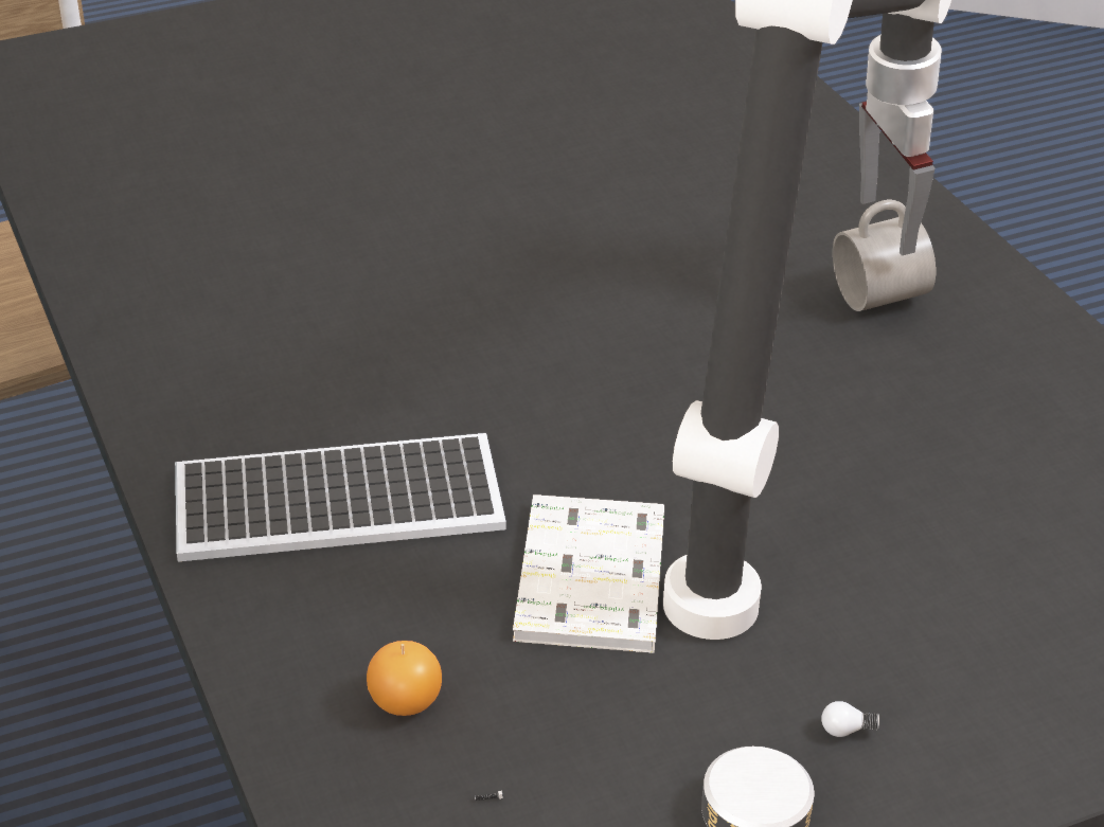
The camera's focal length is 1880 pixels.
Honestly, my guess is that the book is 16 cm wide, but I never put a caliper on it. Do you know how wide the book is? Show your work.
Distance ~ 167.4 cm
Edges: (523, 568), (658, 578)
Span in the image = sqrt((658 - 523)**2 + (578 - 568)**2) = 135 px
Real span = distance * span in the image / focal length = 167.4 * 135 / 1880 = 12.0 cm
